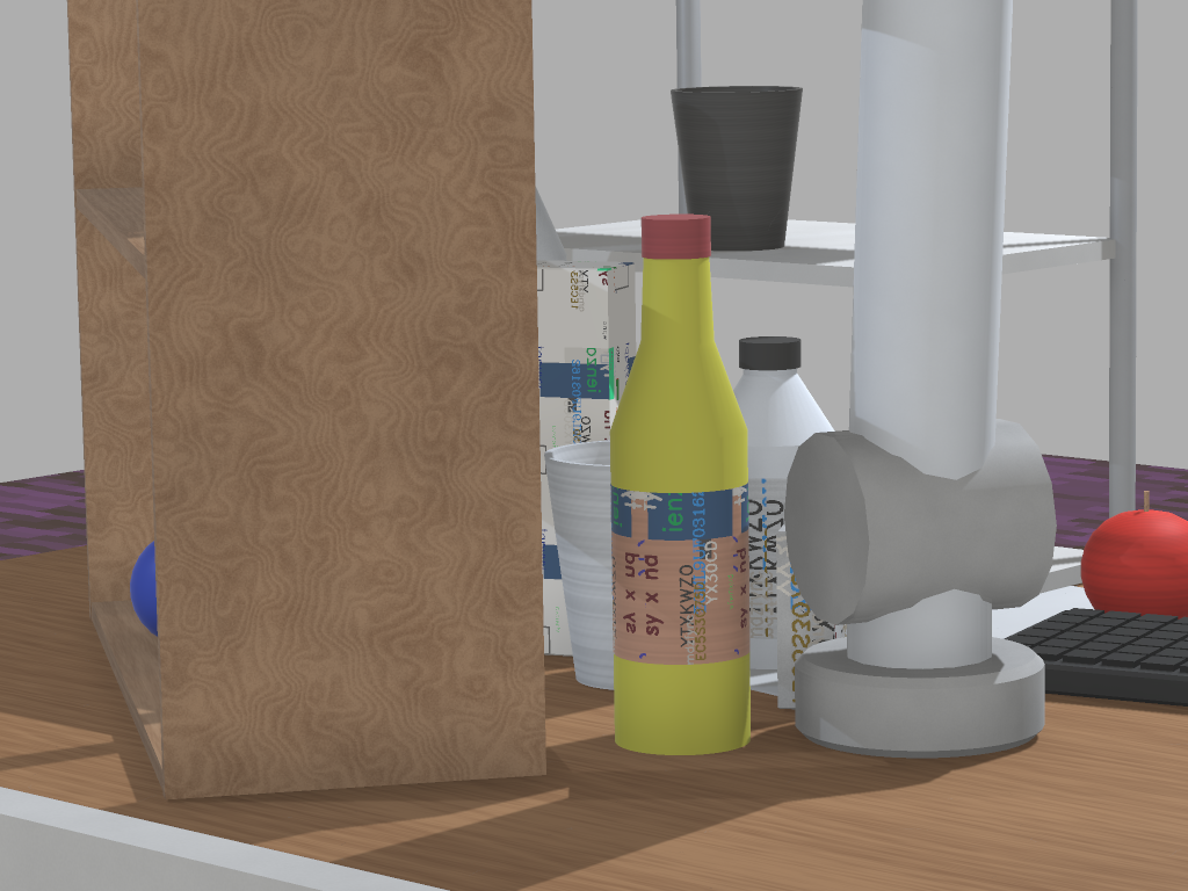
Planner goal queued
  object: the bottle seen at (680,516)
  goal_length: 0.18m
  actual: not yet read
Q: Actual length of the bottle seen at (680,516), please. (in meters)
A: Around 0.23m, longest side.
